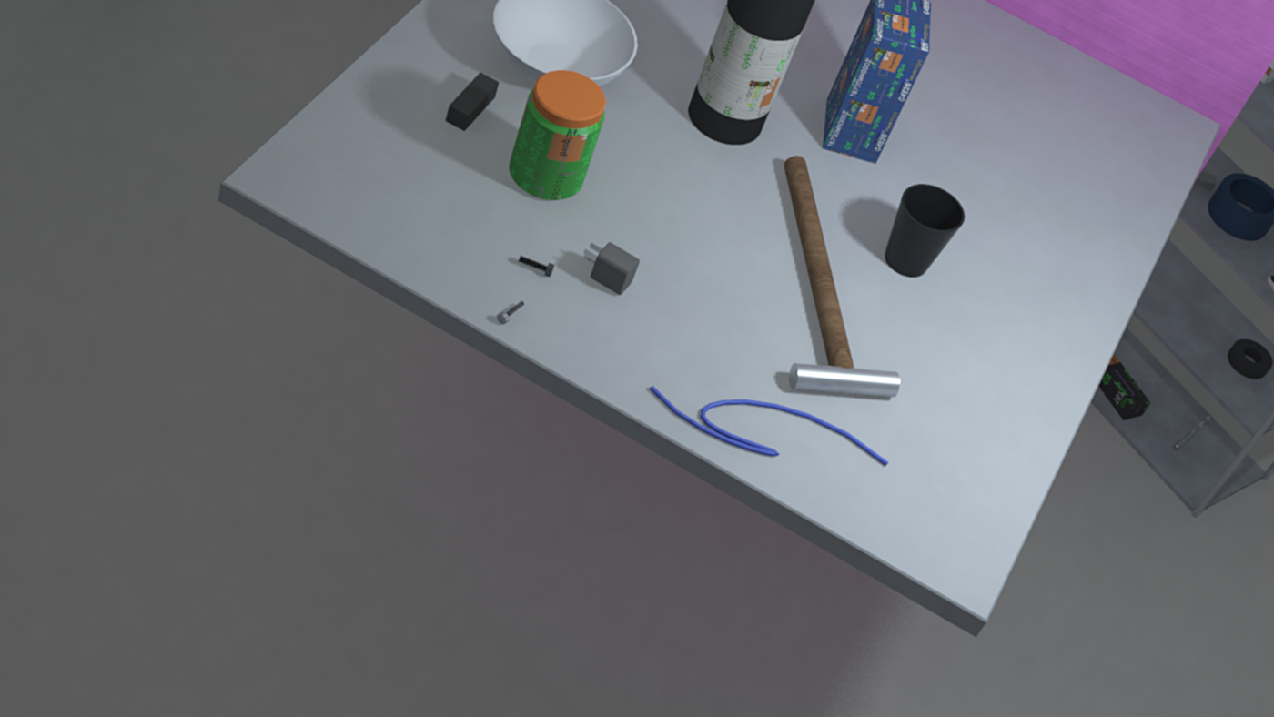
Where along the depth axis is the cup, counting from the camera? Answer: Approx. 2.08 m.
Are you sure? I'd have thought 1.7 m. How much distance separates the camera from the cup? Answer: Approx. 2.08 m.
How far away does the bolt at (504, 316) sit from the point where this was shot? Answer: Approx. 1.94 m.
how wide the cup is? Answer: Approx. 0.06 m.
